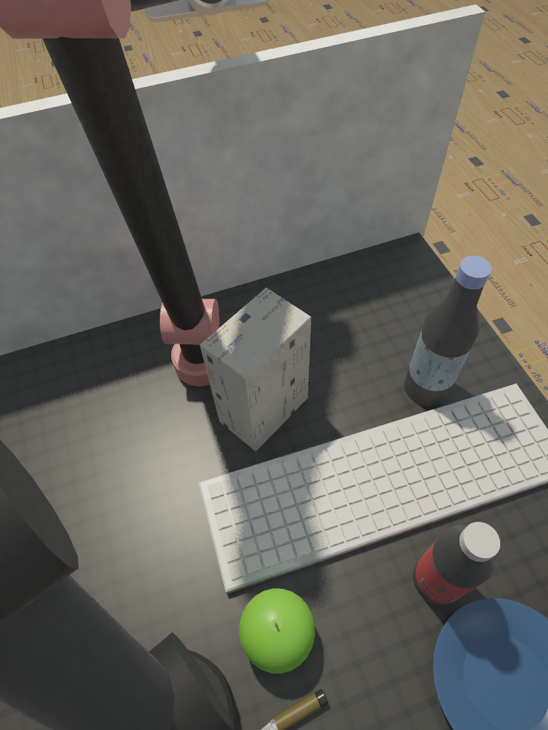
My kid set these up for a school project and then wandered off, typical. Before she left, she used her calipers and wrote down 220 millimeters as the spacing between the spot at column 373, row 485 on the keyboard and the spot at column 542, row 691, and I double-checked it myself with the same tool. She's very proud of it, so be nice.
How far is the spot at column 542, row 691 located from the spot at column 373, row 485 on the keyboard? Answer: 220 millimeters
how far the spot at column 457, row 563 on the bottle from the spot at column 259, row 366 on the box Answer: 223 millimeters
